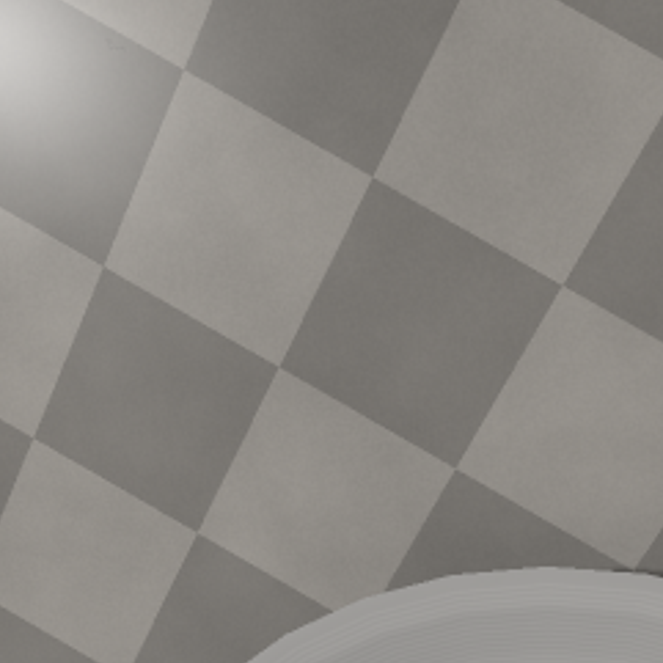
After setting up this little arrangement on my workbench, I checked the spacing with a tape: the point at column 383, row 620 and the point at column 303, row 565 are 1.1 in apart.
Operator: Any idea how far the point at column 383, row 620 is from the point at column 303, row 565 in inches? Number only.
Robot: 1.1
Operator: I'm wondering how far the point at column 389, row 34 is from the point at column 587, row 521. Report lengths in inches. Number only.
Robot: 3.8
